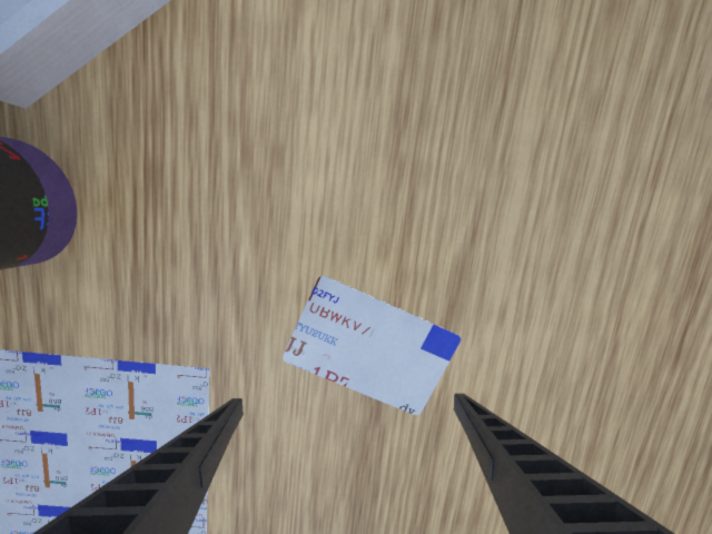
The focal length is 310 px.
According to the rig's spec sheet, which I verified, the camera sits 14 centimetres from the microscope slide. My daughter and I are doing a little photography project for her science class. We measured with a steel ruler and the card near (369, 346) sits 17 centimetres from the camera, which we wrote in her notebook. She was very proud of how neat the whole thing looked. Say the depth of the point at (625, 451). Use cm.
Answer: 18.5
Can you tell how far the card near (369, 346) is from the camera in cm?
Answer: 17
